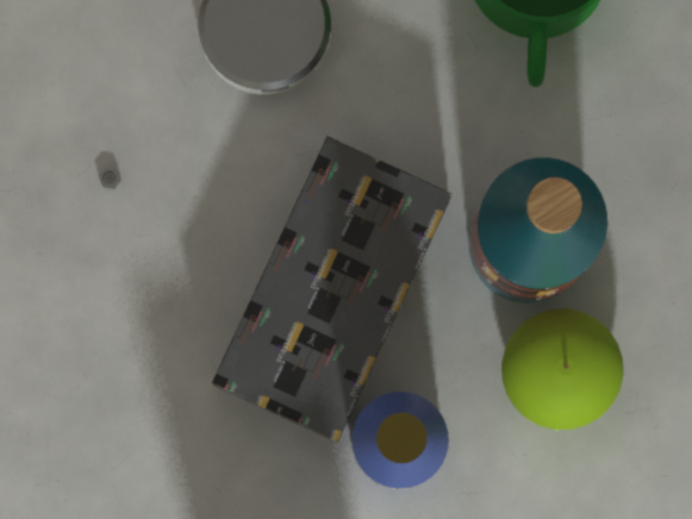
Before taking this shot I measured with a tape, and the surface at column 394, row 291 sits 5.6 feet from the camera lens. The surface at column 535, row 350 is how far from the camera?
5.6 feet

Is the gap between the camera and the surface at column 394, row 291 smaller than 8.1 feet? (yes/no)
yes

